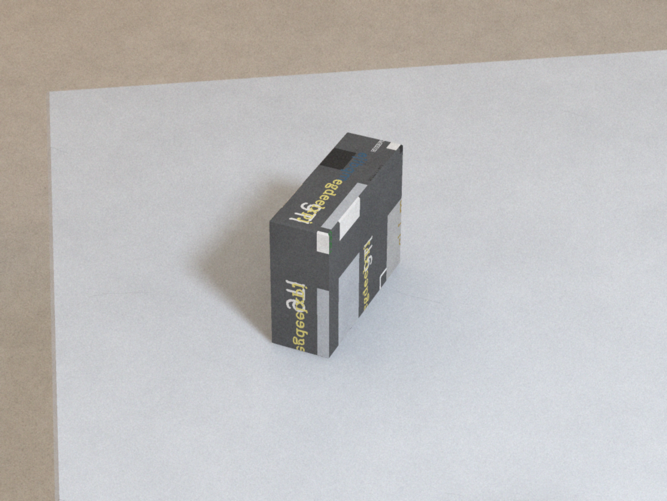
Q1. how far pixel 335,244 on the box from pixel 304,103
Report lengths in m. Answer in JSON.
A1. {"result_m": 0.24}

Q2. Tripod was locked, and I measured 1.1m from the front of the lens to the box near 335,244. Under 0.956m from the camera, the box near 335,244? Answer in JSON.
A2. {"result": false}

